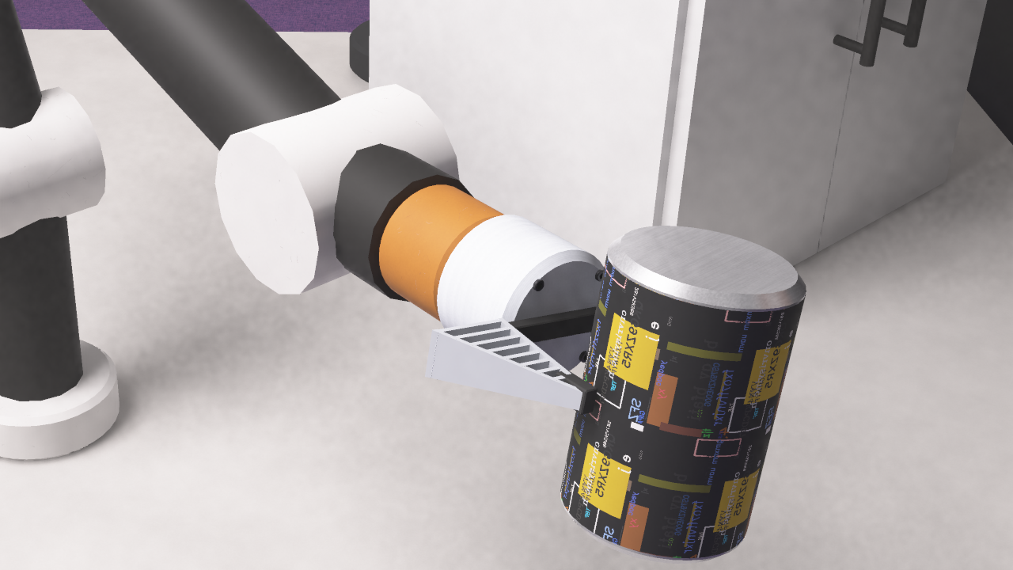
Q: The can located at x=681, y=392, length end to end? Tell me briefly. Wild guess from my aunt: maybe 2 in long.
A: The longest visible dimension of the can located at x=681, y=392 is 5 in.
